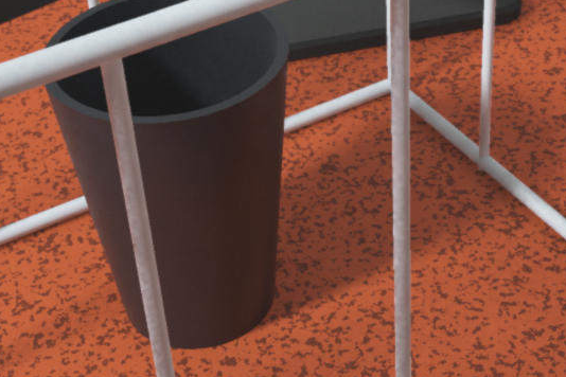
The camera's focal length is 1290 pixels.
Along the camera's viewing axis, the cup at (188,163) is 337 mm out.
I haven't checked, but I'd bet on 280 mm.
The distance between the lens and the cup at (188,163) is 337 mm.
